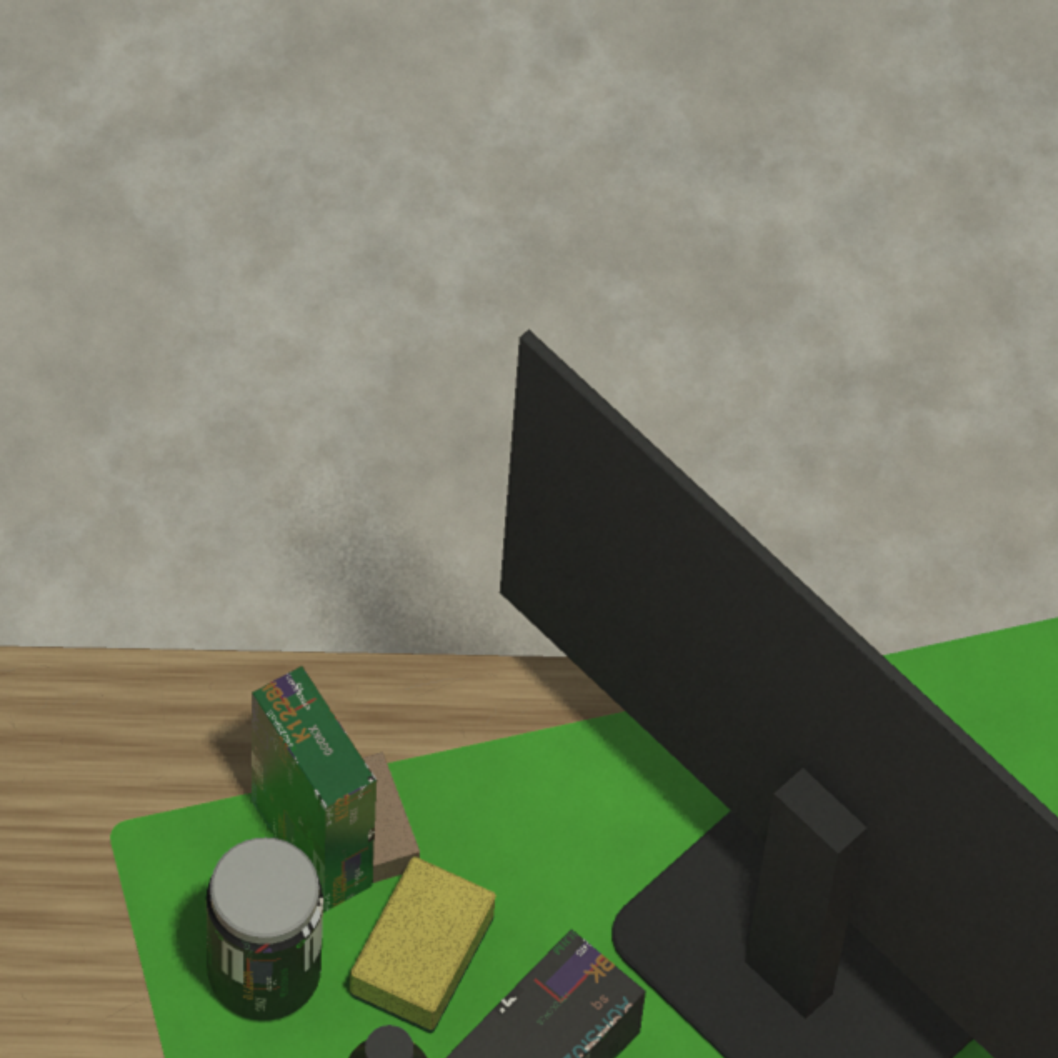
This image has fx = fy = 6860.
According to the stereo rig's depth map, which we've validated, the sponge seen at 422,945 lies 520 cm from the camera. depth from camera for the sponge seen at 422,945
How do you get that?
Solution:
Depth = 520.0 cm (given)
No estimate is needed, so the answer is 520.0 cm.
